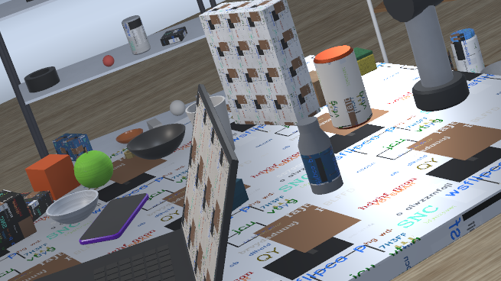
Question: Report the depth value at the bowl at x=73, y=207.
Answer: 6.3 feet.

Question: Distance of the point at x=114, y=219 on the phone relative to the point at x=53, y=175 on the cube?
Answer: Approximately 0.8 feet.

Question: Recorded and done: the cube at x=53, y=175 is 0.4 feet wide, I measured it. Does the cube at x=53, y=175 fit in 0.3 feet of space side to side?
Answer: Nope.

